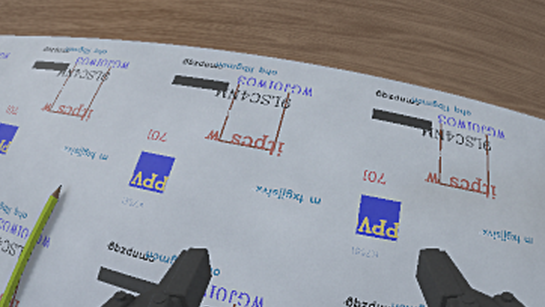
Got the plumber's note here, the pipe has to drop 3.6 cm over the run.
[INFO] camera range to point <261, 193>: 25.6 cm
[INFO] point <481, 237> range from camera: 23.4 cm
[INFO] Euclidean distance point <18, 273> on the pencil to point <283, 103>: 23.5 cm
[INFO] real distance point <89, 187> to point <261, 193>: 12.8 cm
